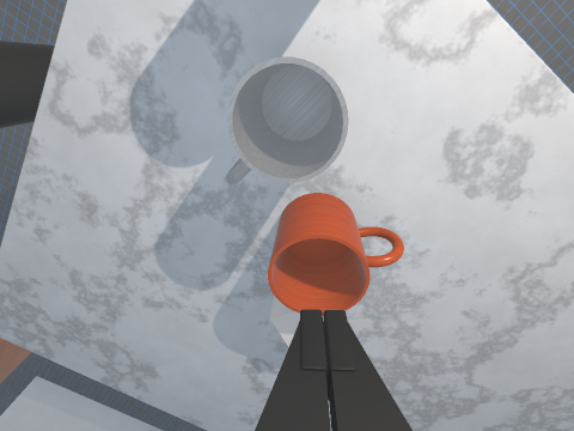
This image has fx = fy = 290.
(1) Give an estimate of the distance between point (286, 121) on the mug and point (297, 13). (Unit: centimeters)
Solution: 8.5 centimeters.
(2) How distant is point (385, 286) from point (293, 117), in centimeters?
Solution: 22.8 centimeters.
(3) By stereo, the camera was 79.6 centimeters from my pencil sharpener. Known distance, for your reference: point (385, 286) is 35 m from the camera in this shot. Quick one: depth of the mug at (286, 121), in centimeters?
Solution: 27.1 centimeters.
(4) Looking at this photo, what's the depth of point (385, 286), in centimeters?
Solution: 35 m can't be right. It looks like about 35.3 centimeters.
